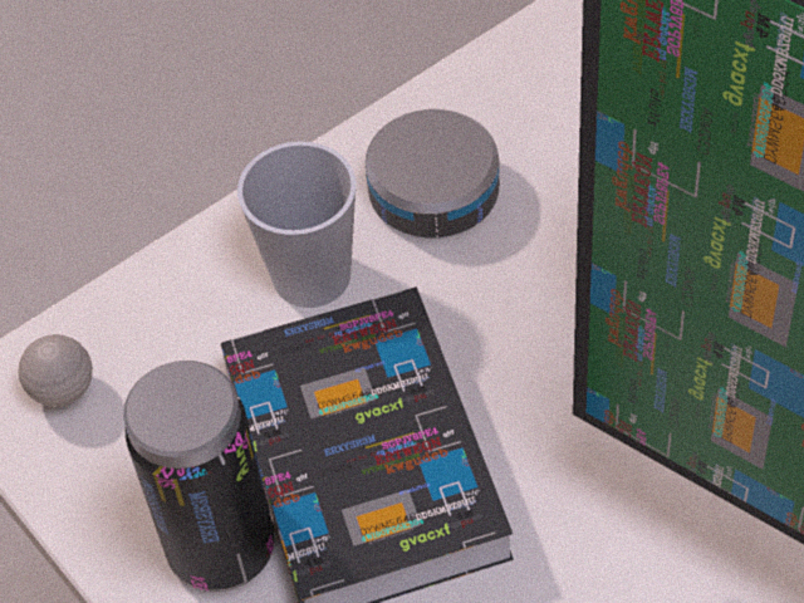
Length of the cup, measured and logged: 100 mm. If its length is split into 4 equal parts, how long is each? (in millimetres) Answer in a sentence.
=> That comes to 25 millimetres.
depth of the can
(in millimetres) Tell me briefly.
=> 1159 millimetres from the camera.
